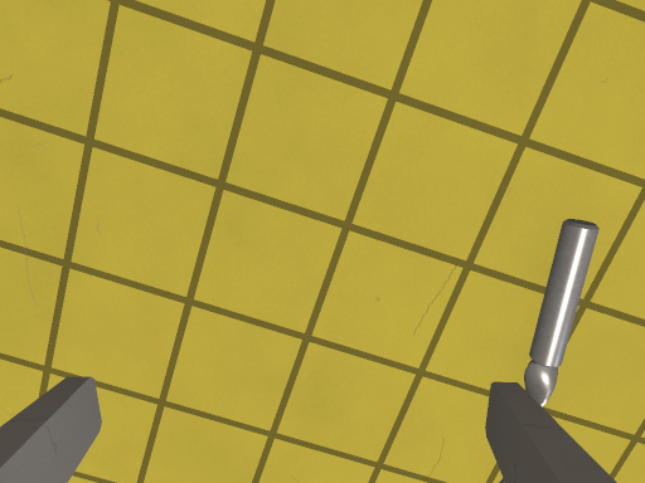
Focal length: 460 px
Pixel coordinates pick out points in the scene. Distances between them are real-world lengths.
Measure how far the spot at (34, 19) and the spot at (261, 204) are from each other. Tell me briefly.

About 7.5 cm apart.

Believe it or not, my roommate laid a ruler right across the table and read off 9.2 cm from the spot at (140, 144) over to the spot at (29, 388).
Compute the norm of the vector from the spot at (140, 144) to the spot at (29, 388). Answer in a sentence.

The answer is 9.2 cm.

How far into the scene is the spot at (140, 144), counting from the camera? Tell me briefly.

12.9 cm from the camera.

